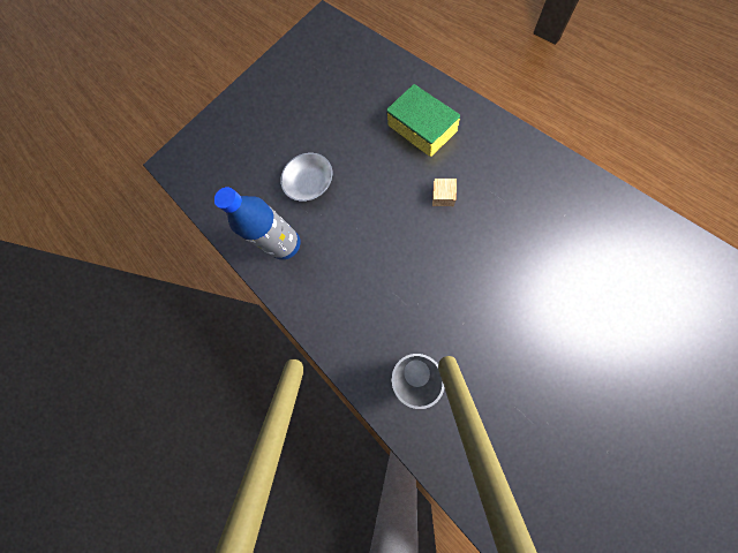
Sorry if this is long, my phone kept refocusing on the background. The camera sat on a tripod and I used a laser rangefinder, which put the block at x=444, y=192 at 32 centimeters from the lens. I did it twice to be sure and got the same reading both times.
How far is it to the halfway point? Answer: 16 centimeters
